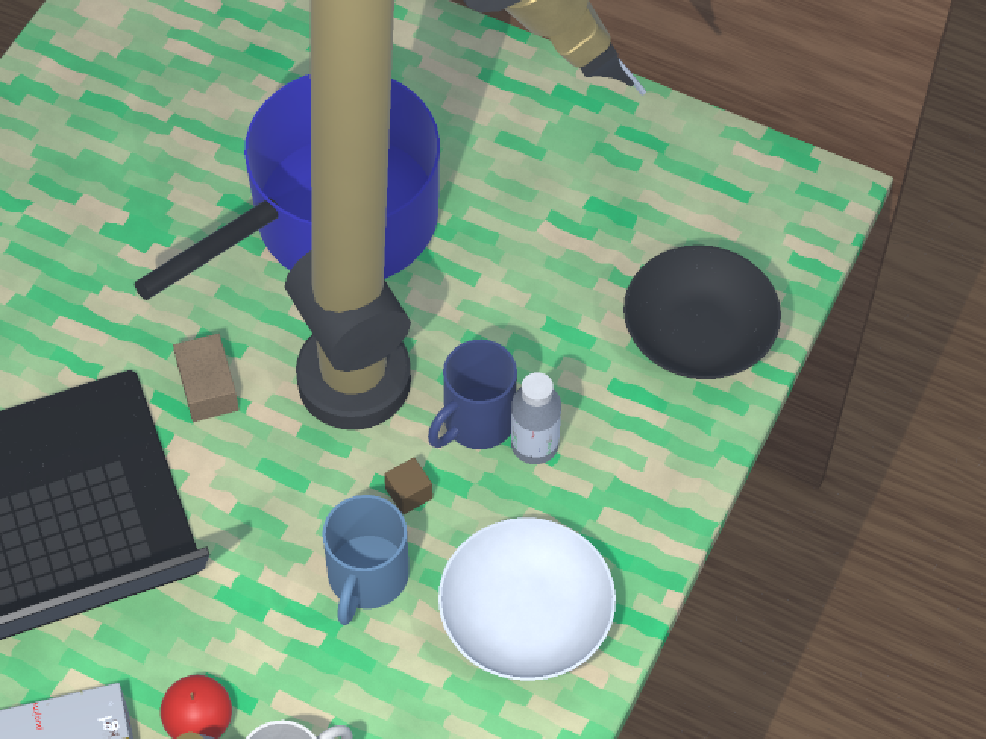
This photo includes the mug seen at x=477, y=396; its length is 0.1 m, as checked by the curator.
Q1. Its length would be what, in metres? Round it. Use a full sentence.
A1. Along its longest axis, the mug seen at x=477, y=396 measures 0.1 m.

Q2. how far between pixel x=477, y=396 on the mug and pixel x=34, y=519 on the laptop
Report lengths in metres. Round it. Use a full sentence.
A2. A string stretched from pixel x=477, y=396 on the mug to pixel x=34, y=519 on the laptop would measure 0.4 m.

